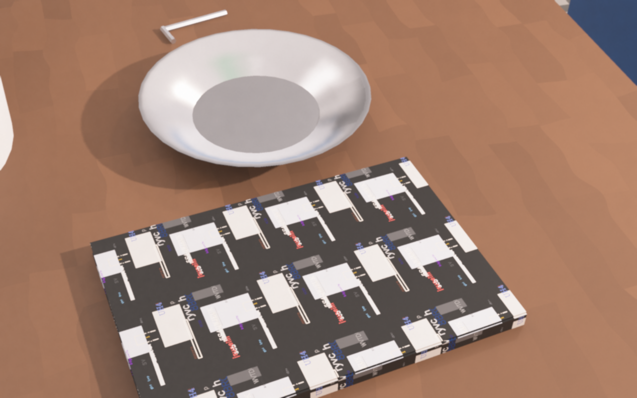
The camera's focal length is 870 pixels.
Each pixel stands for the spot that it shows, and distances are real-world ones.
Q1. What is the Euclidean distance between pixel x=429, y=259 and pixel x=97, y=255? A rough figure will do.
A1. Estimated: 19 centimeters.

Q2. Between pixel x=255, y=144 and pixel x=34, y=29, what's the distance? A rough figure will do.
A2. That's roughly 23 centimeters.

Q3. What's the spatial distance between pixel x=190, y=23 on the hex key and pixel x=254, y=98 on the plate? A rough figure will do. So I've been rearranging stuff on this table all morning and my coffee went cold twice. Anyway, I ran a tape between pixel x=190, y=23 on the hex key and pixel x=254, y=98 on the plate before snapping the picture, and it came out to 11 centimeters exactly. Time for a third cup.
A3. Straight line: 11 centimeters.

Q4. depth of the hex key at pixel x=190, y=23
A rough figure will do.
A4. It's 66 centimeters away.

